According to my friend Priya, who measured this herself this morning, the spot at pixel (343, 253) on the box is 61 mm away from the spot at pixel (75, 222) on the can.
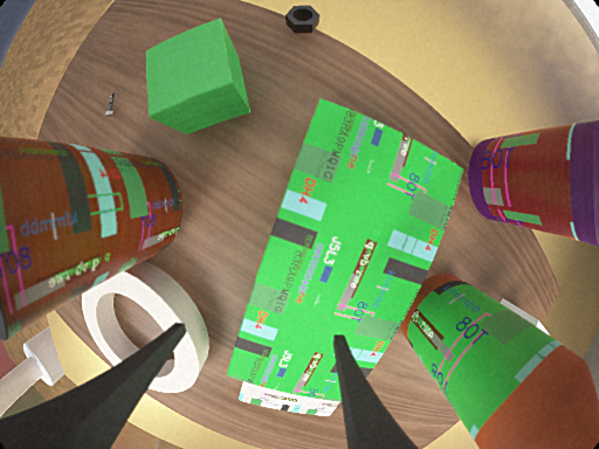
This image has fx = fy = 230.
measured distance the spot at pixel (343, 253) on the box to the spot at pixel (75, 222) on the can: 61 mm
